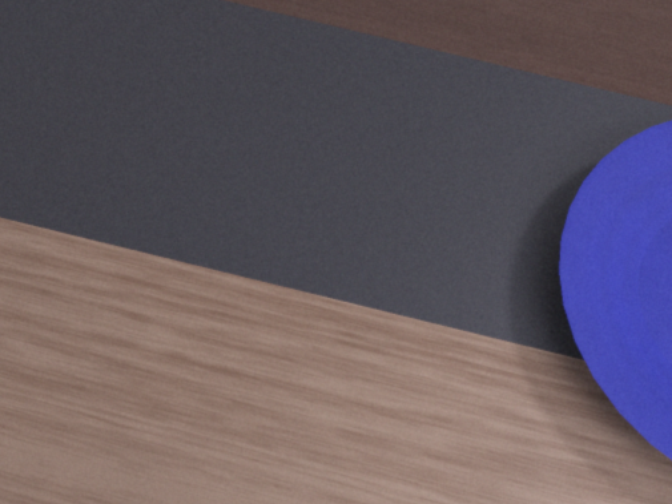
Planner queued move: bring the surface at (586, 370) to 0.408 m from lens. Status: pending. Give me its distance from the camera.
around 0.297 m

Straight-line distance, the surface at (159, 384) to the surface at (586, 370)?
around 0.187 m

